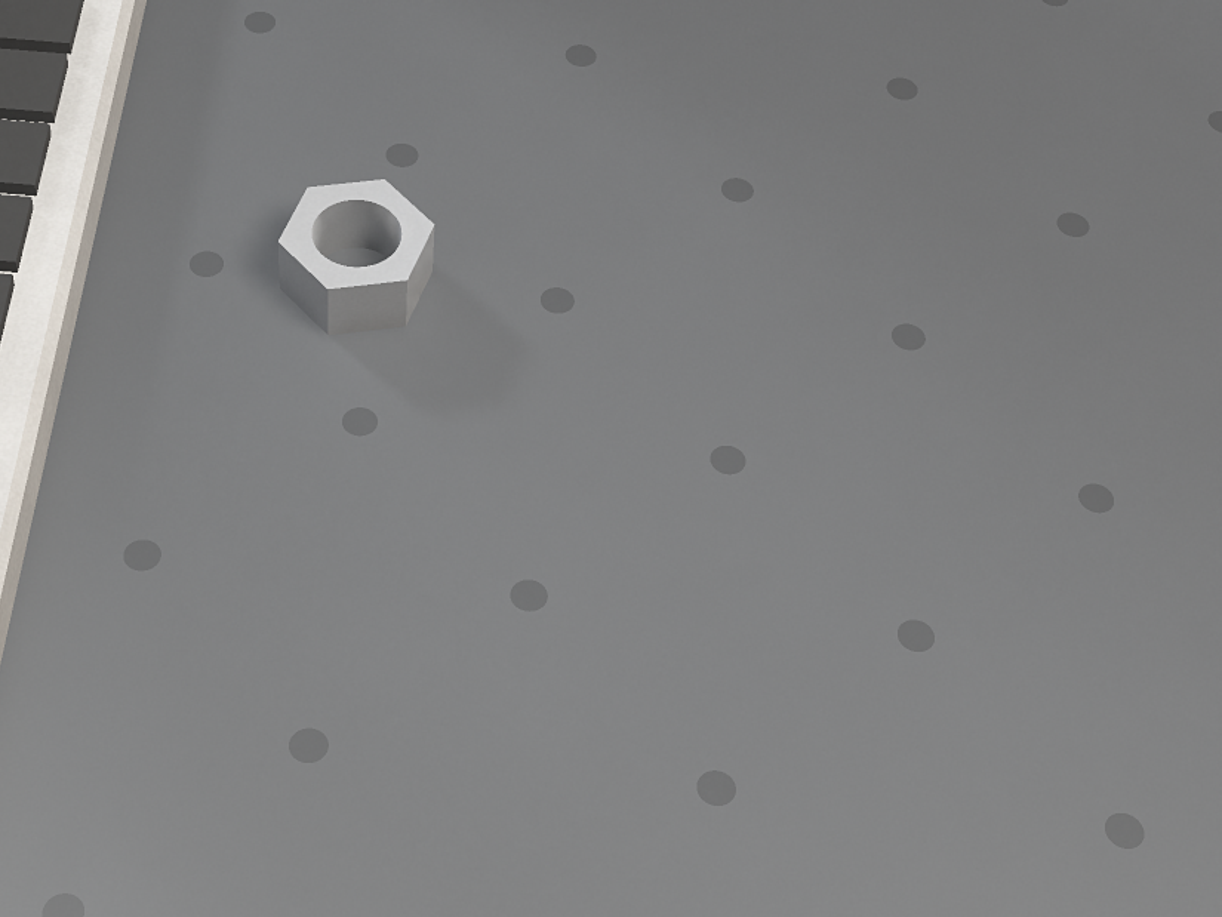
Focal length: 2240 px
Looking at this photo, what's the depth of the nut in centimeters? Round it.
43cm
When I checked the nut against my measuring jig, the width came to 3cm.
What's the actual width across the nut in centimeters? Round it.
3cm
